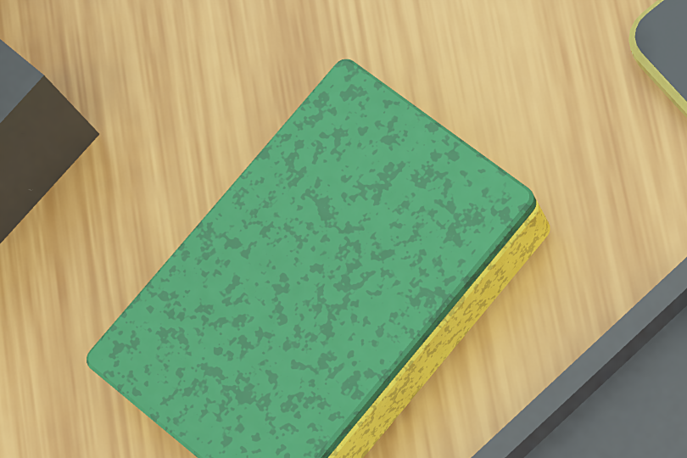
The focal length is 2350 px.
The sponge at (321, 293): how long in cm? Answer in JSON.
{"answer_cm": 11.2}

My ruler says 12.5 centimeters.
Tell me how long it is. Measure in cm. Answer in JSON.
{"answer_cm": 12.5}

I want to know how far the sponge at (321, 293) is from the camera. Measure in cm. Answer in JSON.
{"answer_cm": 71}

